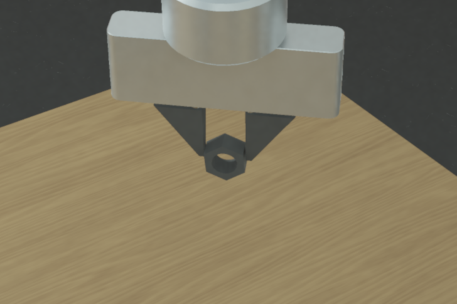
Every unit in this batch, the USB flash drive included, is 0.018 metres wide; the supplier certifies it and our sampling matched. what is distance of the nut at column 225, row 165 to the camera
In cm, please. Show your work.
True span ≈ 2.7 cm
Edge pixels: (204, 158), (245, 154)
Apparent span = √((245 - 204)² + (158 - 154)²) = 41 px
Focal length ≈ 1350 px
Depth = focal length × true span / apparent span = 1350 × 2.7 / 41 = 88.9 cm
